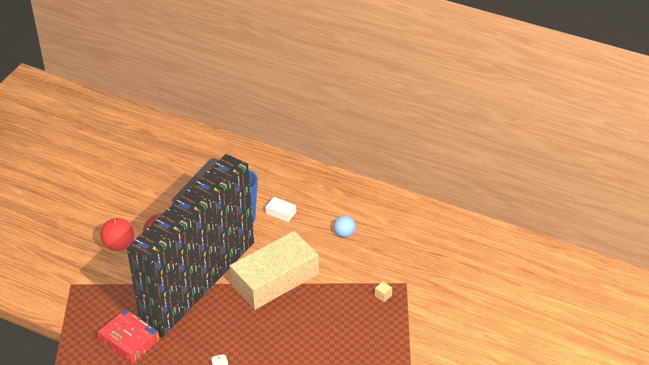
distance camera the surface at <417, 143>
2.69 meters.

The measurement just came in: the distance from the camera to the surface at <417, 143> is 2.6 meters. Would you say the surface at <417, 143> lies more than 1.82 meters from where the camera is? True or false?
True.

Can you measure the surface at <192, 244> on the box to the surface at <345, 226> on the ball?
0.32 meters.

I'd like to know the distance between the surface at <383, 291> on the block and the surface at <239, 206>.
0.3 meters.

